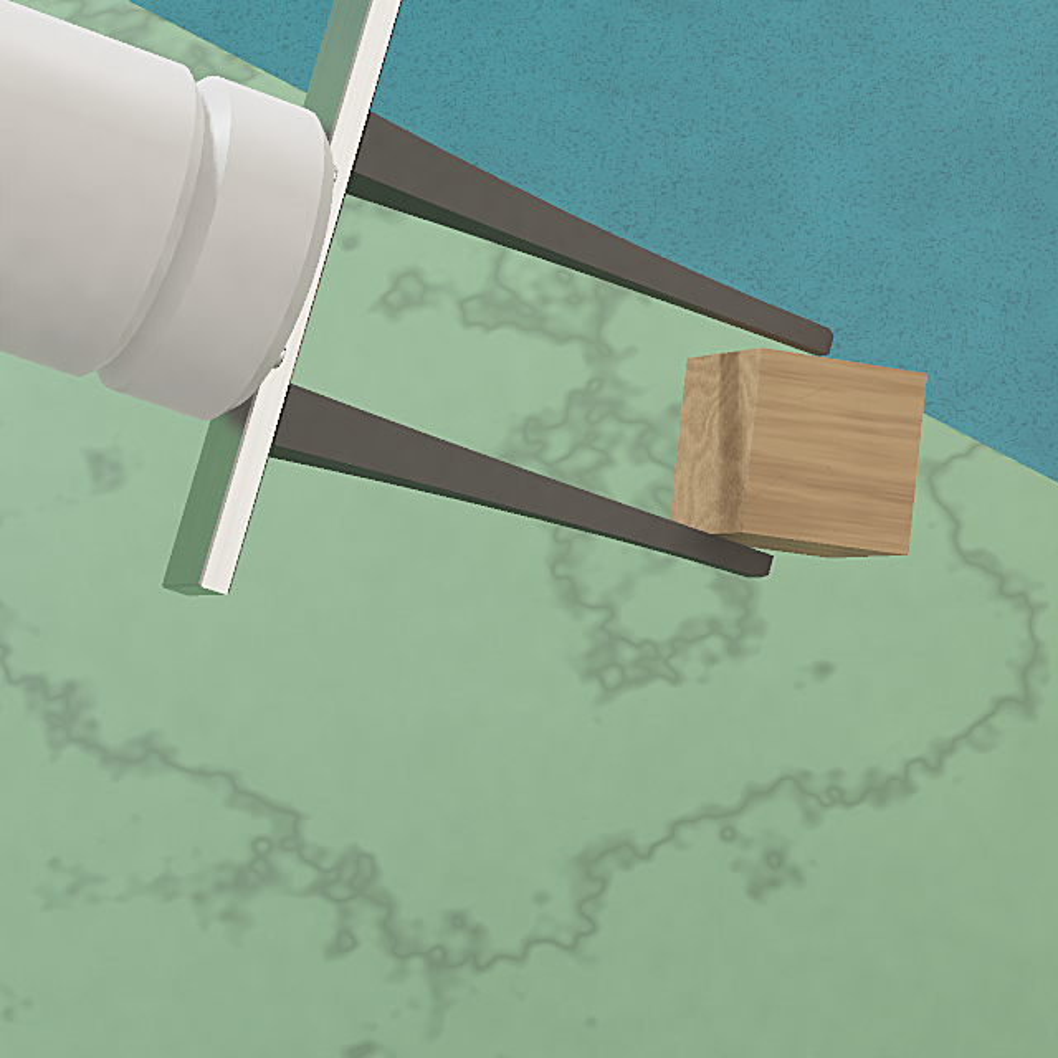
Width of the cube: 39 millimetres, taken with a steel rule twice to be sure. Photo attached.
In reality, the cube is 39 millimetres wide.
